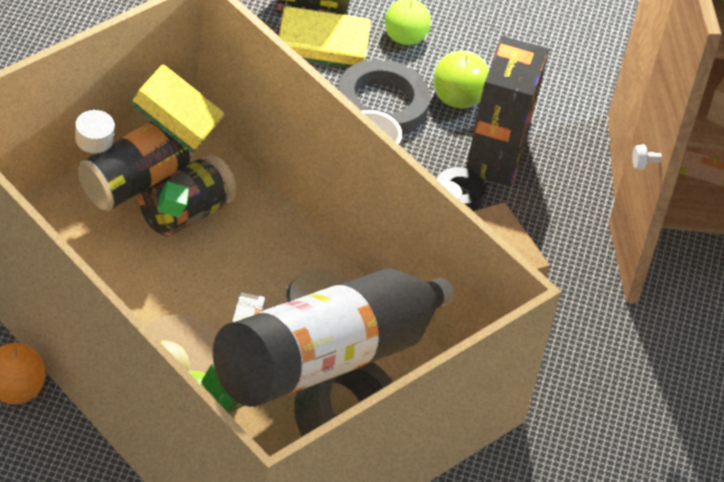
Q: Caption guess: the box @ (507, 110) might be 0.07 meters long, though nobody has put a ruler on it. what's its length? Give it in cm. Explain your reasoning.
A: Distance from the camera: about 289.1 cm
Edges: (488, 180), (523, 41)
Span in pixels = sqrt((523 - 488)^2 + (180 - 41)^2) = 143 px
Focal length: about 2380 px
True span = distance from the camera * span in pixels / focal length = 289.1 * 143 / 2380 = 17.4 cm
